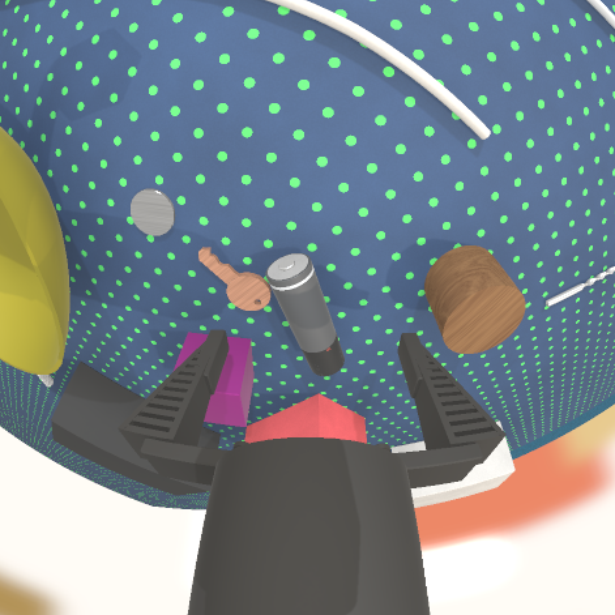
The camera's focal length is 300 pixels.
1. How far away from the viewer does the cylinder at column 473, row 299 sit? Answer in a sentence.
I'd estimate 10.9 cm.
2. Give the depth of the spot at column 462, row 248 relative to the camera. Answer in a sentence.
The camera is 12.7 cm from the spot at column 462, row 248.
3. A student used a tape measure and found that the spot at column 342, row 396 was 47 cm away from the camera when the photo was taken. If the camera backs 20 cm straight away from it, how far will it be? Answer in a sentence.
Going by the figure you gave, it's 67 cm.
